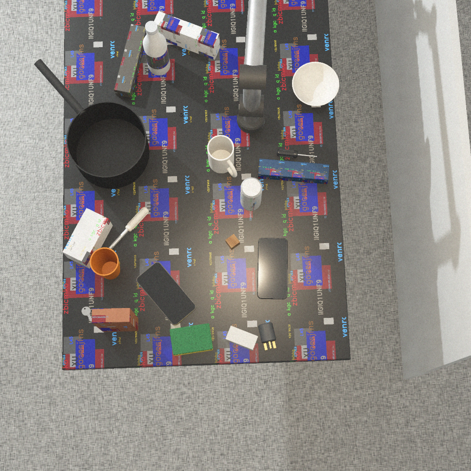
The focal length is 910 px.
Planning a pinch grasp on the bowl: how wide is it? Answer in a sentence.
My estimate is 0.4 feet.
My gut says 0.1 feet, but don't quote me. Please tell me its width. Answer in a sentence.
I'd estimate 0.4 feet.
